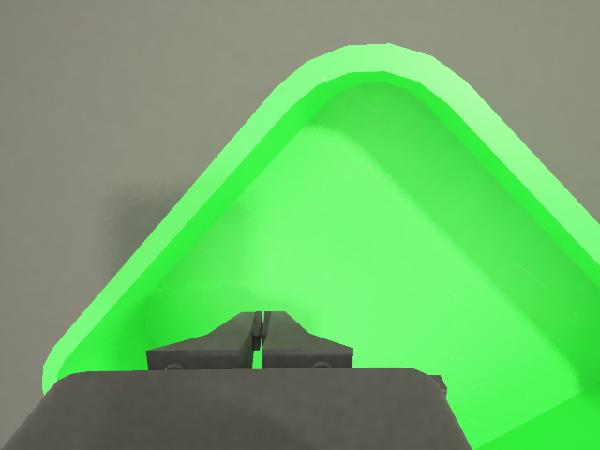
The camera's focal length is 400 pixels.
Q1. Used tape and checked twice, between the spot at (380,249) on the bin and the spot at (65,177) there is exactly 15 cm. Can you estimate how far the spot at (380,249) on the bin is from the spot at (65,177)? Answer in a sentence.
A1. The direct distance between the spot at (380,249) on the bin and the spot at (65,177) works out to 15 cm.

